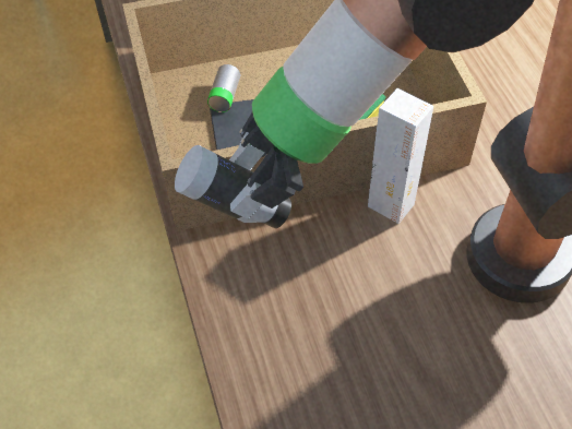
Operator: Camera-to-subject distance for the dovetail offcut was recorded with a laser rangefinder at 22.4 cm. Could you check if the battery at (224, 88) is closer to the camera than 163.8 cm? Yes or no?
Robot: Yes.
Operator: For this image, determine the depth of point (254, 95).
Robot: 113.2 cm.
